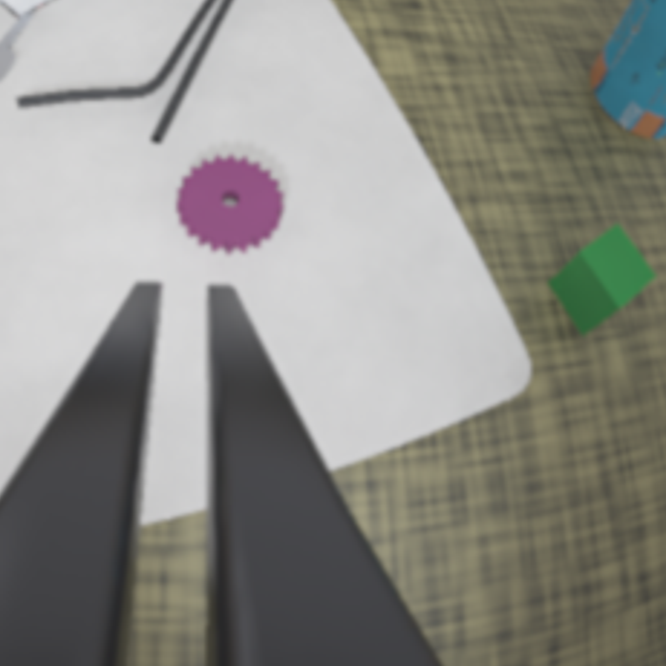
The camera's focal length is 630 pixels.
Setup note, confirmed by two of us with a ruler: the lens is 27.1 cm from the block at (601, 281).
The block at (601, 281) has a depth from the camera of 27.1 cm.
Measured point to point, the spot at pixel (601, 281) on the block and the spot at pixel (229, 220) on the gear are 16.9 cm apart.
